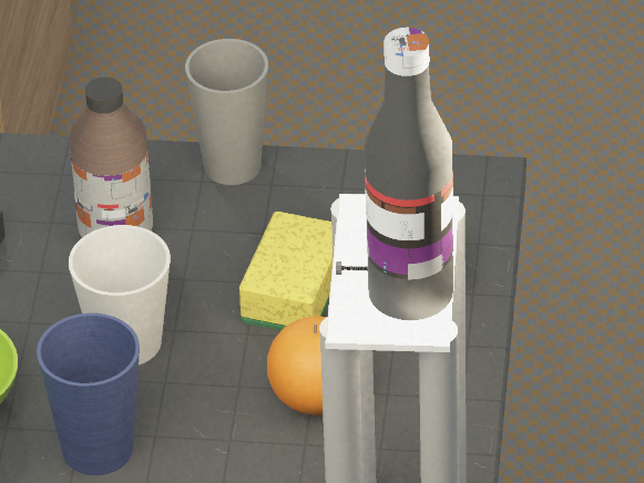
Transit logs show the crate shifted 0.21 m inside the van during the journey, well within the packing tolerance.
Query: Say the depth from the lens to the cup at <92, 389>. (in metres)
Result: ~3.04 m
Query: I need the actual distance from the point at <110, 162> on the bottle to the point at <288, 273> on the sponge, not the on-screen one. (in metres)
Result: ~0.17 m
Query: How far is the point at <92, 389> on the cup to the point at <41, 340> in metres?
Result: ~0.06 m
